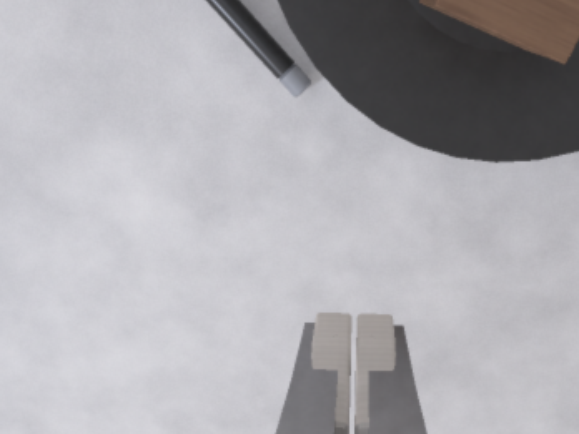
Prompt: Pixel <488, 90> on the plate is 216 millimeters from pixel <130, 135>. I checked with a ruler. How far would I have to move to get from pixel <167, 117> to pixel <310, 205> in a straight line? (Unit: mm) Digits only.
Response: 102

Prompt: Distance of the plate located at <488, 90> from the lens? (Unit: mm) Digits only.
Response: 289

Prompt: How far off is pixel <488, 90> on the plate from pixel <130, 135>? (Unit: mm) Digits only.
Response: 216

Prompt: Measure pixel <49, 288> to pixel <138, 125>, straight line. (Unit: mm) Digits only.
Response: 144

